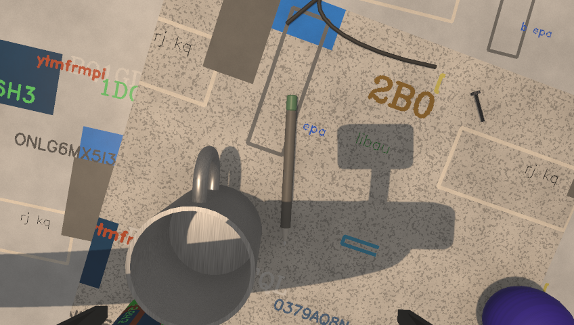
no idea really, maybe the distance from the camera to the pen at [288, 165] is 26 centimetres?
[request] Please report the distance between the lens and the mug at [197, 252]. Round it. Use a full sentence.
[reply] In camera coordinates, the mug at [197, 252] has a depth of 30 centimetres.
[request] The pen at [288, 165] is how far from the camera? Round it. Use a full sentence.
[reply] The pen at [288, 165] sits 29 centimetres from the camera.
